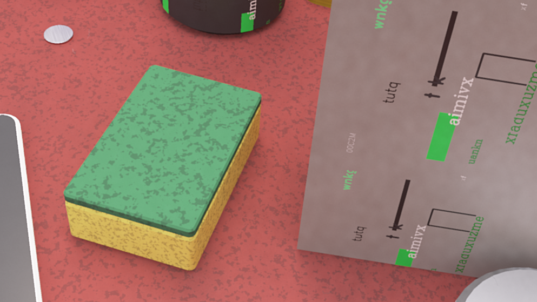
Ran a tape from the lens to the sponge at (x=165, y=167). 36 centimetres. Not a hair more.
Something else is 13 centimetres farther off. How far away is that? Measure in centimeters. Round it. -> 49
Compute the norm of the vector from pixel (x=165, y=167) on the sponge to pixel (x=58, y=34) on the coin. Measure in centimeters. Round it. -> 15
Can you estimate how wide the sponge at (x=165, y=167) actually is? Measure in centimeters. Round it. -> 7
